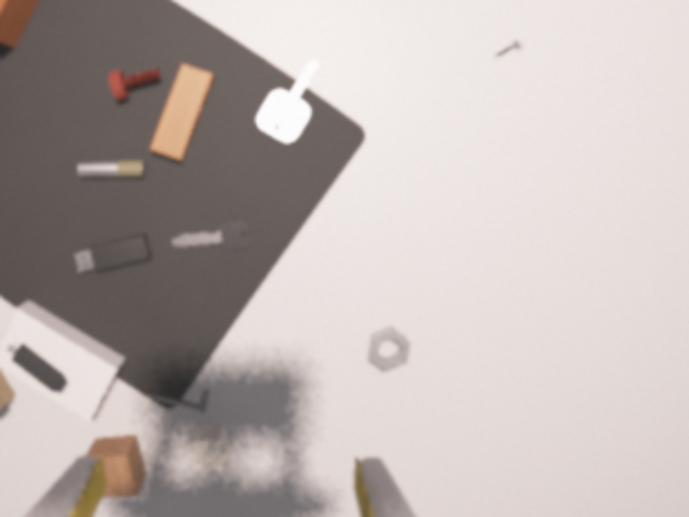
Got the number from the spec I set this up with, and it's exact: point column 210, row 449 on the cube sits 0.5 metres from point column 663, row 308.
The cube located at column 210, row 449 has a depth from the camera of 0.501 metres.
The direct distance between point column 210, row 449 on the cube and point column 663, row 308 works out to 0.5 metres.
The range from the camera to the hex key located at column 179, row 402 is 0.518 metres.
